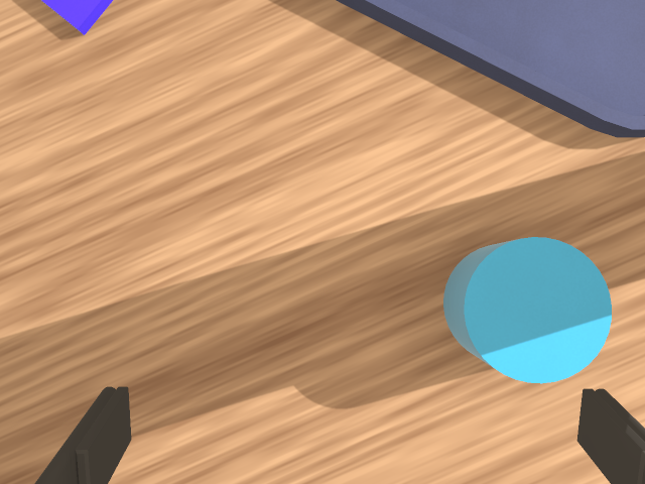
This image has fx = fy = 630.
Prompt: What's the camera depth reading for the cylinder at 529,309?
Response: about 19.9 cm

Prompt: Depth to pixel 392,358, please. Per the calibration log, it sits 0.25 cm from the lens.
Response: I think there's been a mix-up: it looks like 24.4 cm, not 0.25 cm.

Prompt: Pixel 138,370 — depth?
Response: about 24.9 cm

